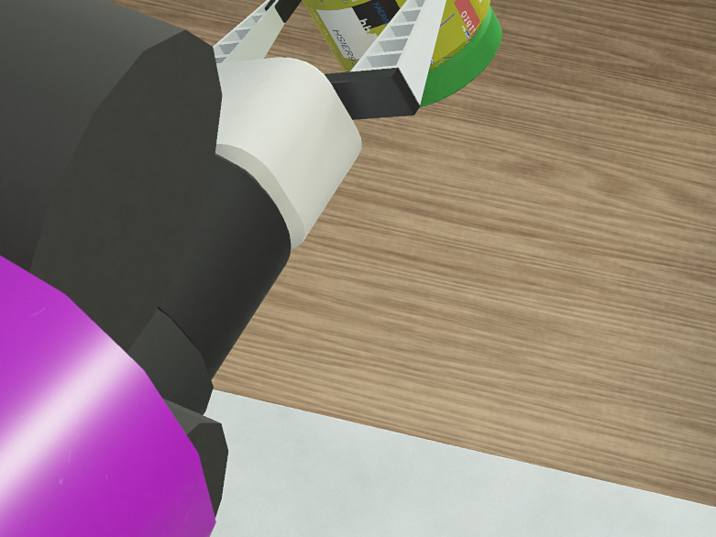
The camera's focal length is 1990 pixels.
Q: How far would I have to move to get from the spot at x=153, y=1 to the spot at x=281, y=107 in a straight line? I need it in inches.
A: The spot at x=153, y=1 and the spot at x=281, y=107 are 63.4 inches apart.
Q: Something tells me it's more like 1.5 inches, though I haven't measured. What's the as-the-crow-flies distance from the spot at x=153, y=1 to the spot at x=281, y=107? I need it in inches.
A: Between the spot at x=153, y=1 and the spot at x=281, y=107, the distance is 63.4 inches.
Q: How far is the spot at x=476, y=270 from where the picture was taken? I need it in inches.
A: Along the camera's viewing axis, the spot at x=476, y=270 is 80.8 inches out.
